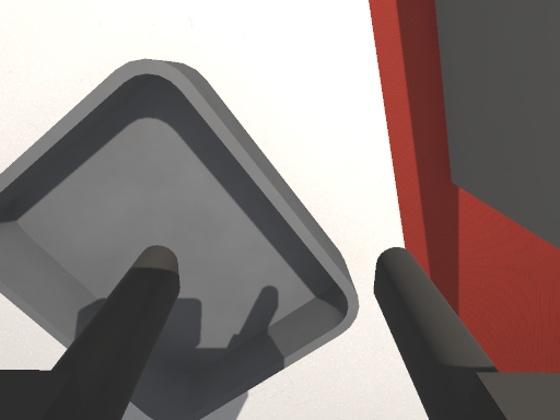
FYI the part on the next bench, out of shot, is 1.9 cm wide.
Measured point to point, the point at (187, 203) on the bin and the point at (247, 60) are 11.3 cm apart.
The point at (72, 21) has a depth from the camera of 24.2 cm.
